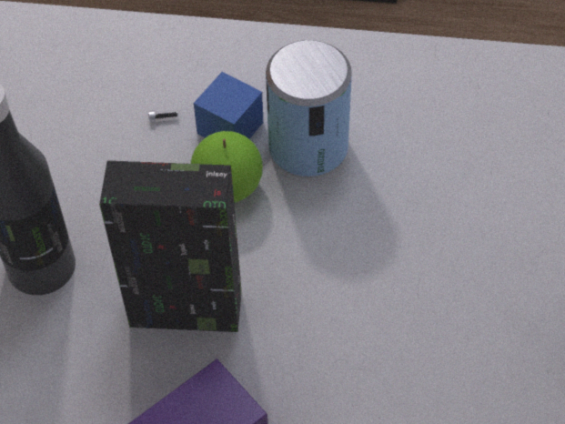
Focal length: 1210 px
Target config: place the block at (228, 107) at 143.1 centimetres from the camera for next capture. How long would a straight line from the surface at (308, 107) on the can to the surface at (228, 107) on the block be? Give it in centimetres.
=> About 10.4 centimetres
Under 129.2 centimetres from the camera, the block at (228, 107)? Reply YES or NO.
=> YES
